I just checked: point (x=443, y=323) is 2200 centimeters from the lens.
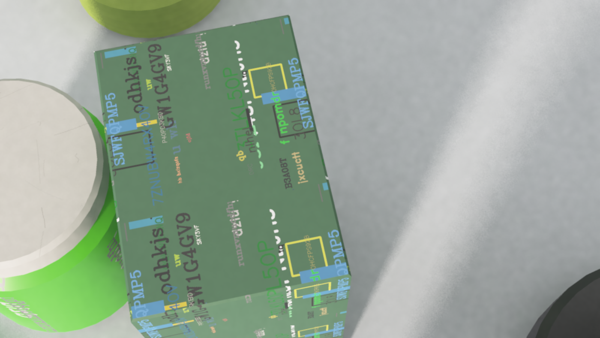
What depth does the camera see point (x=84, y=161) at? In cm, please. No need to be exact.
34 centimeters
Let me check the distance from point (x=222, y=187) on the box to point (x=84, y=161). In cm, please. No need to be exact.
8 centimeters
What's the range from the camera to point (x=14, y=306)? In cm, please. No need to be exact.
36 centimeters
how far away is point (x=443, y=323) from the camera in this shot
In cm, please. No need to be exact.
Roughly 42 centimeters. The 2200 centimeters figure must have the wrong number or unit.
